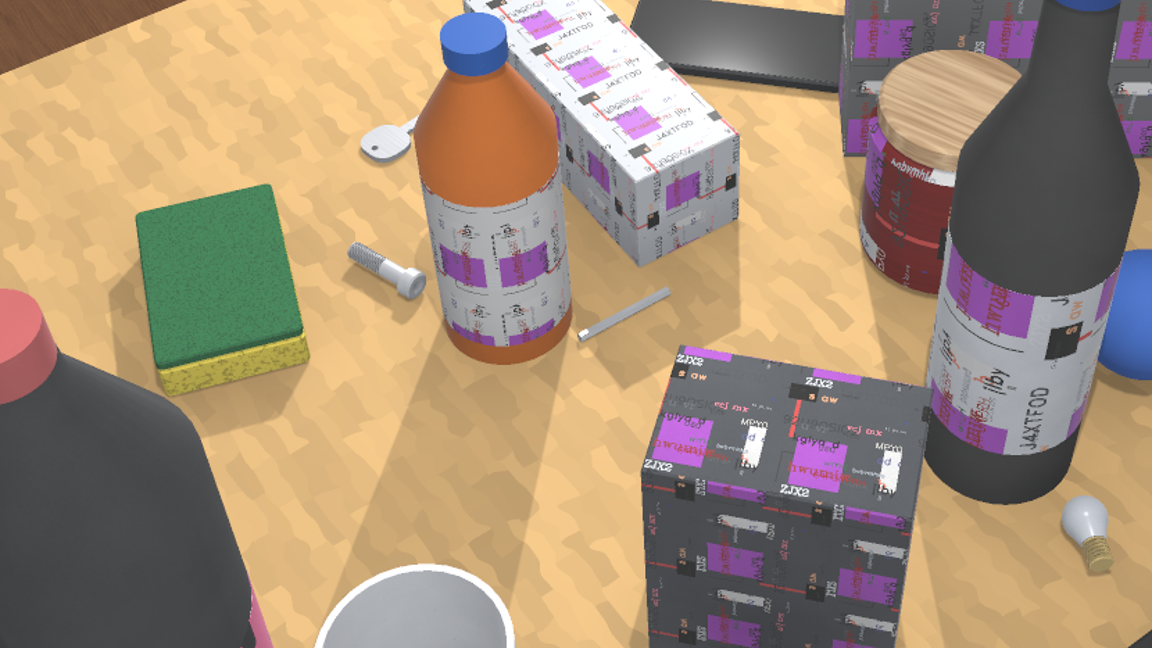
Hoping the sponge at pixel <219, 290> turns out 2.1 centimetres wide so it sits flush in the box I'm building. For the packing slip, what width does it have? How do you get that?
Depth ≈ 85.5 cm
Opposite edges: (147, 305), (291, 273)
Span in the image = √((291 − 147)² + (305 − 273)²) = 148 px
Focal length ≈ 1650 px
Physical span = depth × span in the image ÷ focal length = 85.5 × 148 ÷ 1650 = 7.7 cm
